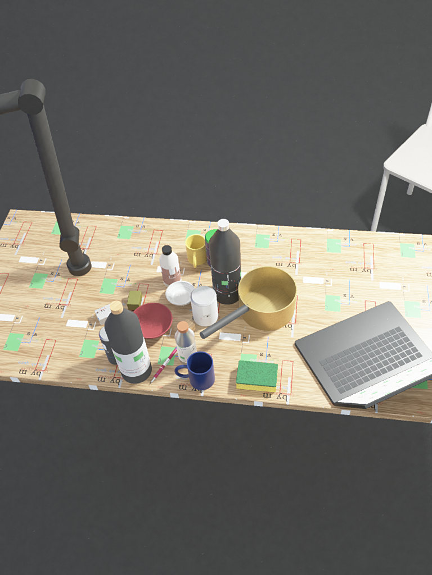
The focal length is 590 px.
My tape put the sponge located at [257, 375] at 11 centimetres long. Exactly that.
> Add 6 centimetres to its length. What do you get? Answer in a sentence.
That comes to 17 centimetres.
